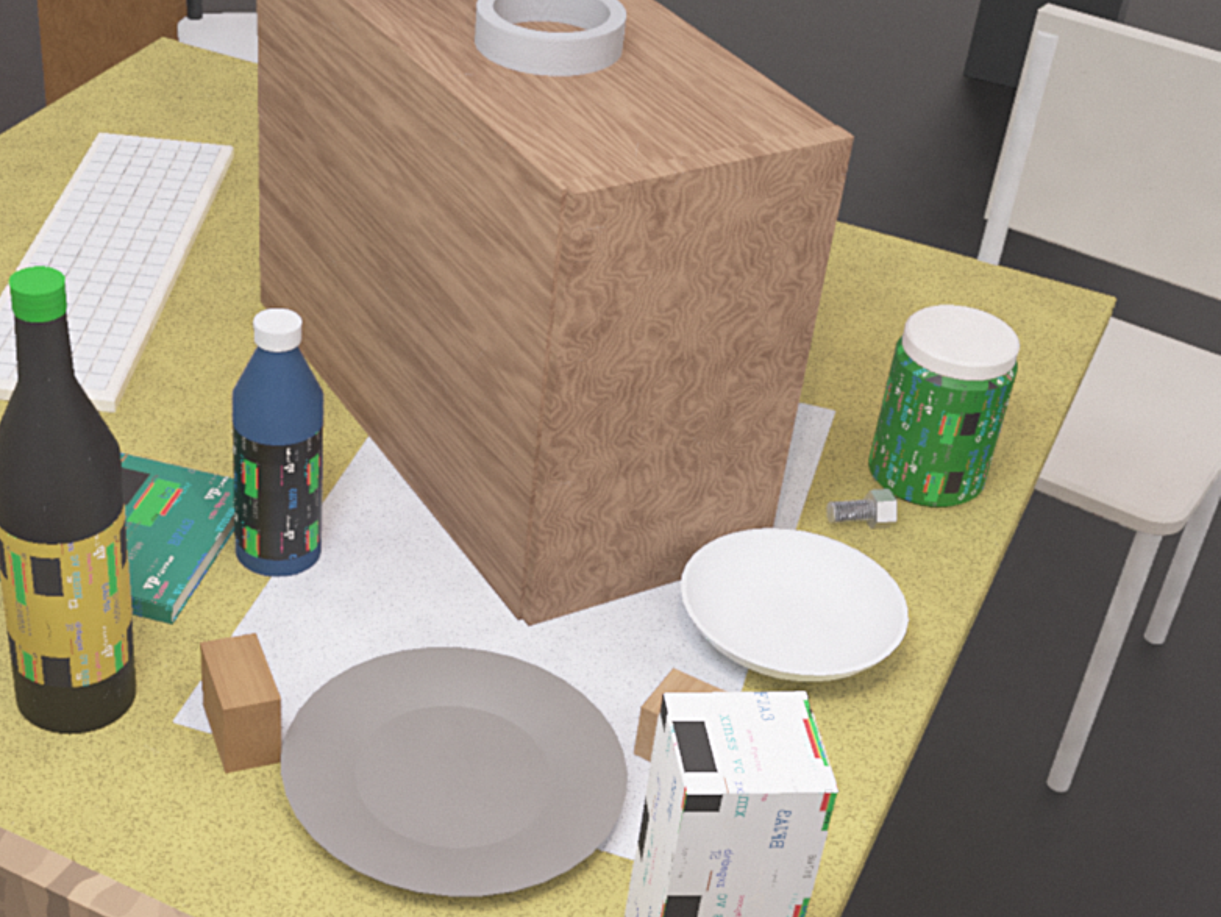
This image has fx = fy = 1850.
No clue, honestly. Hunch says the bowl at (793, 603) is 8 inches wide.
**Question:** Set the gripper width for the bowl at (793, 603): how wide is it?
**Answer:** ~5.9 inches

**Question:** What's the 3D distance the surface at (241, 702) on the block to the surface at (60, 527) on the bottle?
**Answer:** ~5.9 inches

